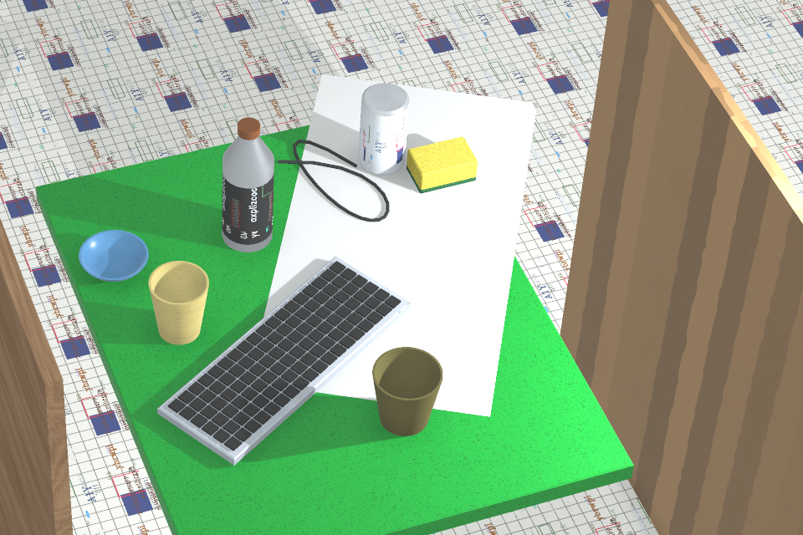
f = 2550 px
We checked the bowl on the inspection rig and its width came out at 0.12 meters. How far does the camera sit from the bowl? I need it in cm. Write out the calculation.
Actual size = 12.0 cm (given)
Endpoints: (79, 255), (148, 255)
Size in the image = 148 − 79 = 69 px
Distance from the camera = focal length × actual size / size in the image = 2550 × 12.0 / 69 = 443.5 cm
